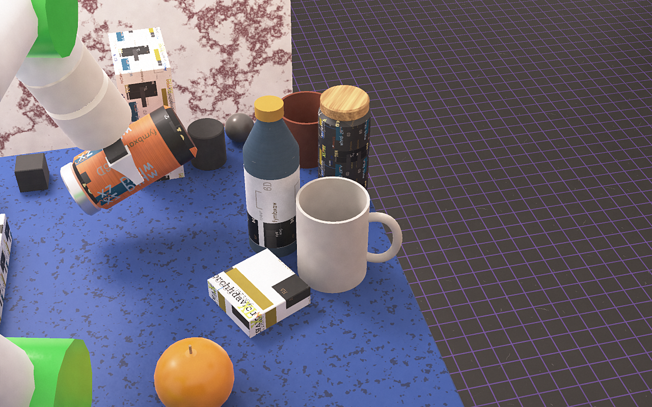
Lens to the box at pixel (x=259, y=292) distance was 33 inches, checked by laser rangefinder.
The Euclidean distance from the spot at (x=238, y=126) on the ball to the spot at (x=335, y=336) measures 13.1 inches.
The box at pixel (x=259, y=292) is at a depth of 33 inches.
